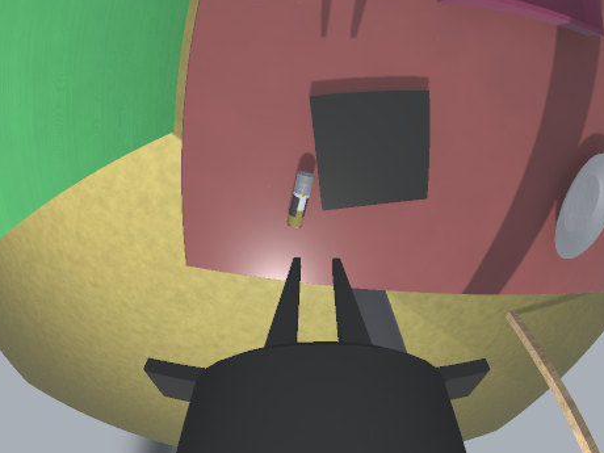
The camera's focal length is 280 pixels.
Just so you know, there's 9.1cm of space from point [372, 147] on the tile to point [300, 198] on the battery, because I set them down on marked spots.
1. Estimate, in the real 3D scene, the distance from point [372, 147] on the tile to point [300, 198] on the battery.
9.1cm
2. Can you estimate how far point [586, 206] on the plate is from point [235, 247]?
roughly 58.9cm
